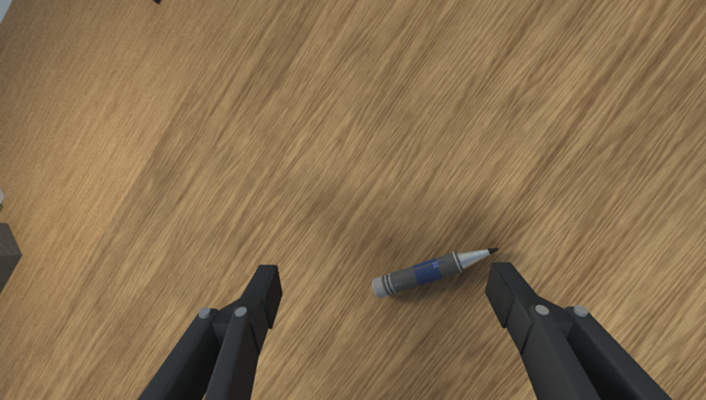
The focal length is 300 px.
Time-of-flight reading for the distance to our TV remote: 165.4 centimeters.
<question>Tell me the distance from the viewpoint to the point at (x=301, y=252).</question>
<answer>33.1 centimeters.</answer>
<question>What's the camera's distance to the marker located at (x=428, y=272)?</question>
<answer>25.9 centimeters.</answer>
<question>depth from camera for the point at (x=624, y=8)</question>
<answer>24.9 centimeters.</answer>
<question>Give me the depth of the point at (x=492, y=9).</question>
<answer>29.2 centimeters.</answer>
